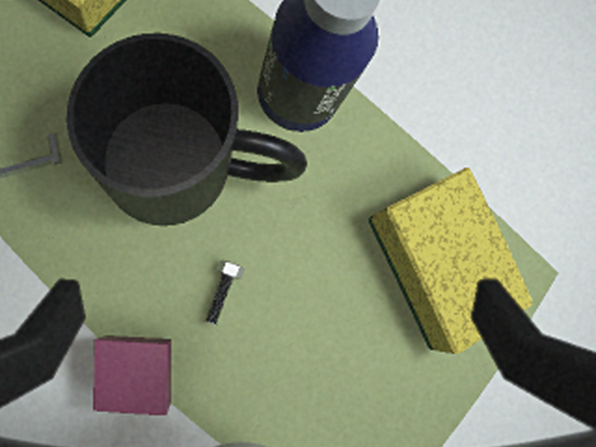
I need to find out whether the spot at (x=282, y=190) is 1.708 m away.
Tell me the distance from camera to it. Around 0.308 m
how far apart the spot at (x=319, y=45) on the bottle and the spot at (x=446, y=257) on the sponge Around 0.13 m
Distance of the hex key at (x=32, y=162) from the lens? Around 0.279 m
